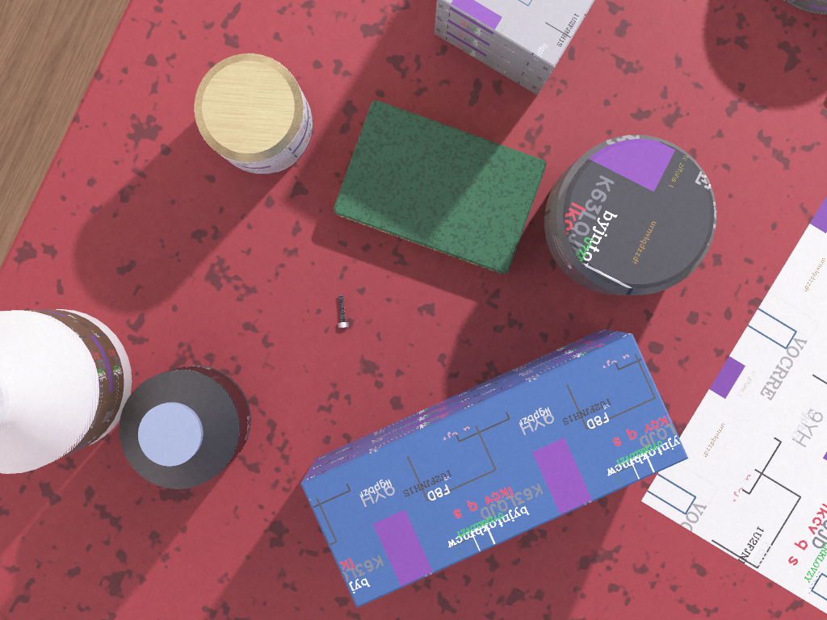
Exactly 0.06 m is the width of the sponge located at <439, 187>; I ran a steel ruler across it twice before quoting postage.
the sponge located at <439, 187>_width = 0.06 m
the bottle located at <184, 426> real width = 0.05 m
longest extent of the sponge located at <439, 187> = 0.09 m
